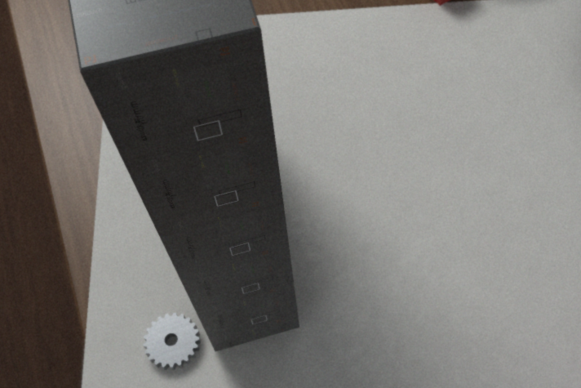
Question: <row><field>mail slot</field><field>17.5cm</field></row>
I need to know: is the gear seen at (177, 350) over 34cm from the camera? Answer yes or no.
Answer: yes

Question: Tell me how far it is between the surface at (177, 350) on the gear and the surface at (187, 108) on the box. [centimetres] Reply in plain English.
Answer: Around 25.7cm.

